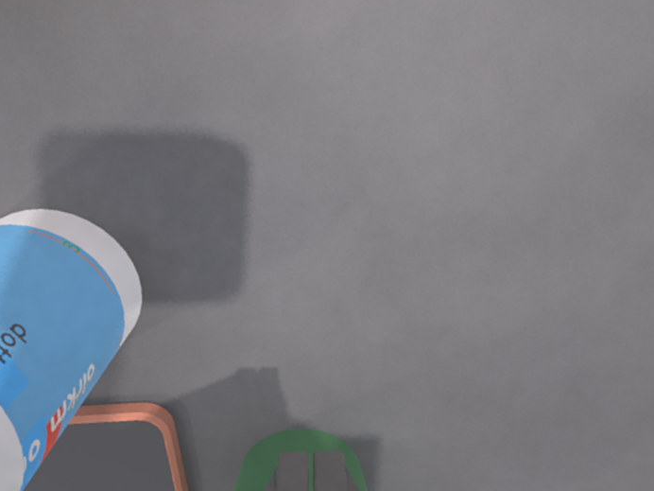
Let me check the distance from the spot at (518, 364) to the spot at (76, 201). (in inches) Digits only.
6.2
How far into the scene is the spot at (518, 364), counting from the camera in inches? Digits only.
6.3
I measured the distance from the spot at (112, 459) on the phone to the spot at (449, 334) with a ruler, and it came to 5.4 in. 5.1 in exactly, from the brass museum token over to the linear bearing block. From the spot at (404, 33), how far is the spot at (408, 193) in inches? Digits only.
1.9
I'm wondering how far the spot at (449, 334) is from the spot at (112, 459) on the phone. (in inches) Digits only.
5.4
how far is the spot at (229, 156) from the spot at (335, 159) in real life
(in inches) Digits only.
1.3
